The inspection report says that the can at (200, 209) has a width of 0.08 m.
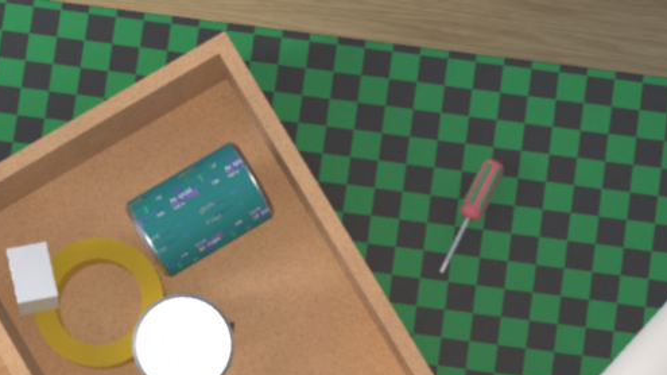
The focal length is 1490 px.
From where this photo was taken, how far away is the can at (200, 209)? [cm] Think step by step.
Actual span = 8.0 cm (given)
Opposite edges: (178, 171), (222, 246)
Apparent span = sqrt((222 - 178)^2 + (246 - 171)^2) = 87 px
Depth = focal length * actual span / apparent span = 1490 * 8.0 / 87 = 137.0 cm
